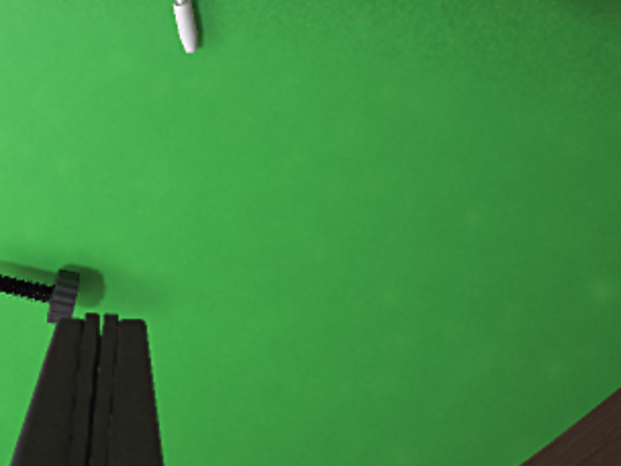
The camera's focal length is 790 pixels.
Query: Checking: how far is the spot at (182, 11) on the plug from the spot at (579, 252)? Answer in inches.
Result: The Euclidean distance from the spot at (182, 11) on the plug to the spot at (579, 252) measures 10.5 inches.
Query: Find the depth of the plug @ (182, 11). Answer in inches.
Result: The plug @ (182, 11) sits 12.1 inches from the camera.
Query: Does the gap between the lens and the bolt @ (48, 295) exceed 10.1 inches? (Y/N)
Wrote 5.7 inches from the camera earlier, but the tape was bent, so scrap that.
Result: Y
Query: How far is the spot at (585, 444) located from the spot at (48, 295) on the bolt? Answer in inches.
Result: The segment joining the spot at (48, 295) on the bolt and the spot at (585, 444) has a length of 70.1 inches.
